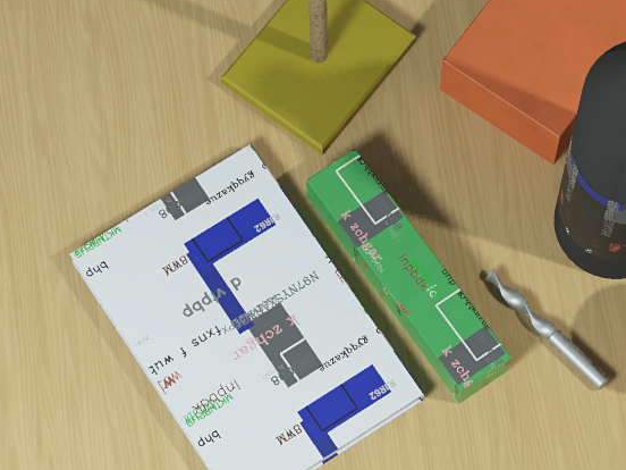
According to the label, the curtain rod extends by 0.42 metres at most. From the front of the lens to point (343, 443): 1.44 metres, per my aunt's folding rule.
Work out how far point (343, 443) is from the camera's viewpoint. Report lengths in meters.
It's 1.44 metres, as stated.

